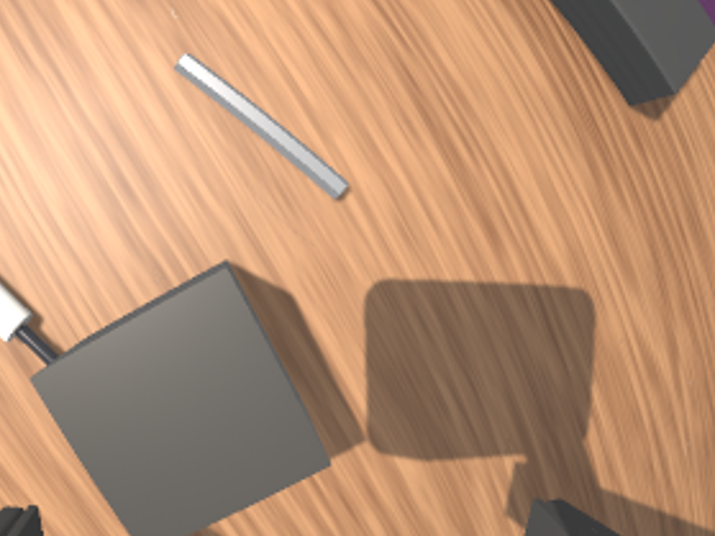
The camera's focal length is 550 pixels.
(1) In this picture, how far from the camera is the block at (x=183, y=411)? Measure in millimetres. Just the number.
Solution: 94
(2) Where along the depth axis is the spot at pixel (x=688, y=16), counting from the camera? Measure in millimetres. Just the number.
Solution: 141
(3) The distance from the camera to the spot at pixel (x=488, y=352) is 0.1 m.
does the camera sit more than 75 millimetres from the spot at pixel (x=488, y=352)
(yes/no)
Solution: yes
